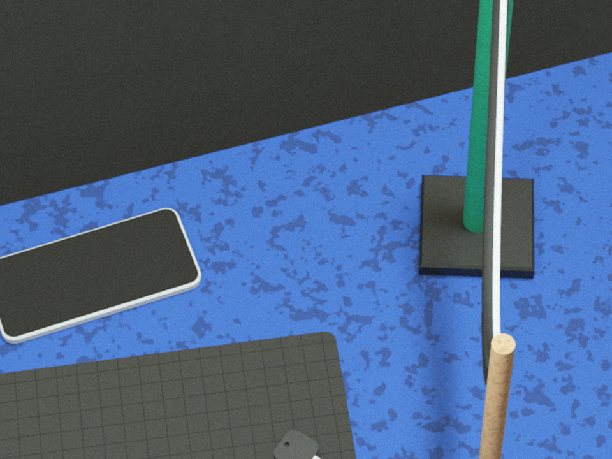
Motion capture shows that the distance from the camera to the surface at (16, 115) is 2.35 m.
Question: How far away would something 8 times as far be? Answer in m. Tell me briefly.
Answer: That would be 18.8 m.

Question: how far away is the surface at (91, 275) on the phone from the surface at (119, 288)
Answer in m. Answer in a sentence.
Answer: The distance from the surface at (91, 275) on the phone to the surface at (119, 288) is 0.03 m.

